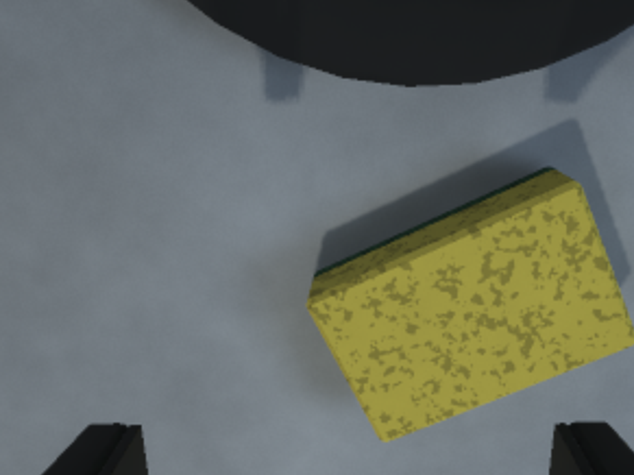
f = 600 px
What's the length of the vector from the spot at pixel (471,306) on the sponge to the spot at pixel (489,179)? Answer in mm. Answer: Around 49 millimetres
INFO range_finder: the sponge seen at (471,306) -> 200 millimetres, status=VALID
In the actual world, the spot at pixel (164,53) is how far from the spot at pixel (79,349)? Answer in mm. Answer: Around 125 millimetres
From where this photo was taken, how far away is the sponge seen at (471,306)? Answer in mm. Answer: 200 millimetres
